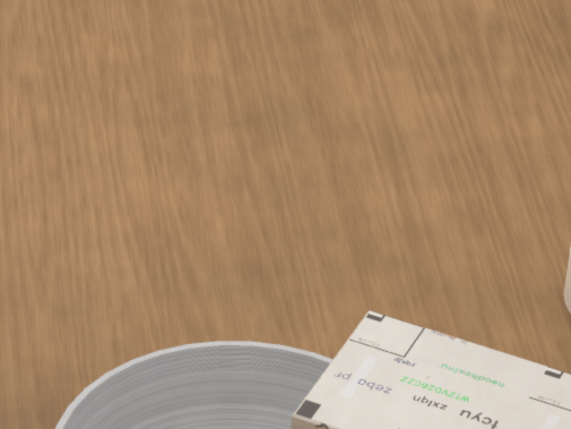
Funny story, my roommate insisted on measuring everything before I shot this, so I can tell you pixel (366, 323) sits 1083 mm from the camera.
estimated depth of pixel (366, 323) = 1083 mm
